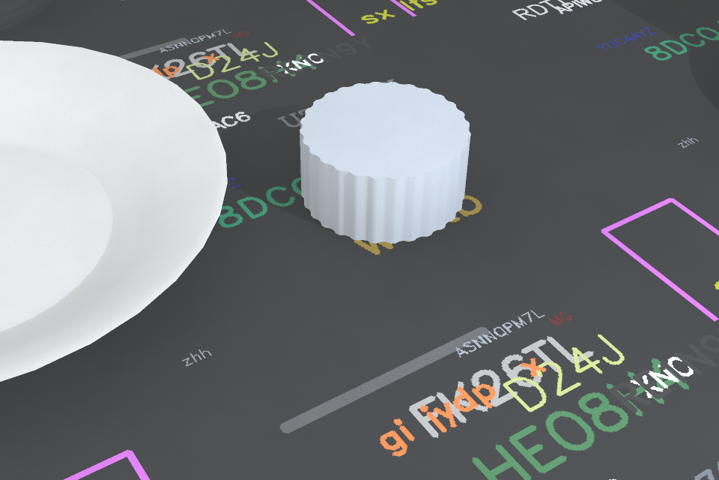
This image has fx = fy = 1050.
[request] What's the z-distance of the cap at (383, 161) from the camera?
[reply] 34.5 centimeters
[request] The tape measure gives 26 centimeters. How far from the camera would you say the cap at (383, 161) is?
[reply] 26 centimeters
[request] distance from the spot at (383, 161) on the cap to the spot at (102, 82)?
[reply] 9 centimeters
